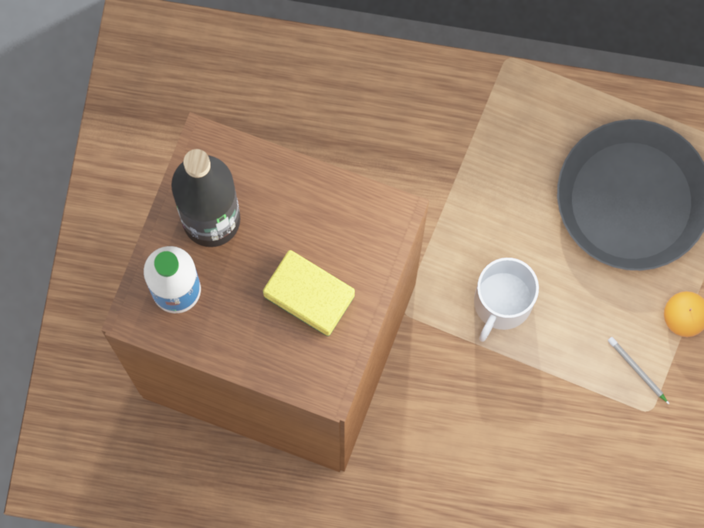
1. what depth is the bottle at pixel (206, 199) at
8.9 ft
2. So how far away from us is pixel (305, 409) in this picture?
9.5 ft
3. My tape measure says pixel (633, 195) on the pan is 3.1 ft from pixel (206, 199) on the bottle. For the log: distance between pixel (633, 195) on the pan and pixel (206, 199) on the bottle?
3.1 ft
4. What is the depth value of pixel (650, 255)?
10.8 ft
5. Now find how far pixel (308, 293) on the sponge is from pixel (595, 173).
2.5 ft
